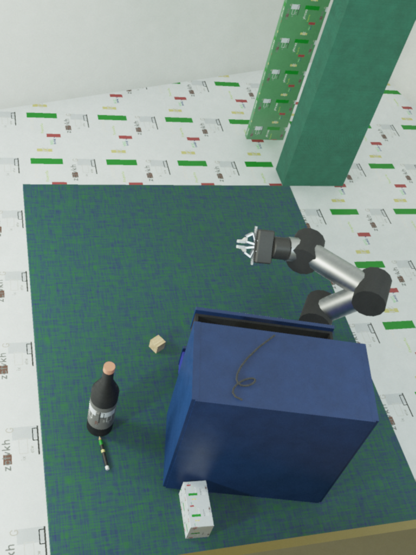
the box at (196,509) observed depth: 1.9 metres
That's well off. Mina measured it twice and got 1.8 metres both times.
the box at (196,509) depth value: 1.8 metres
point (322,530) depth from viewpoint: 1.9 metres
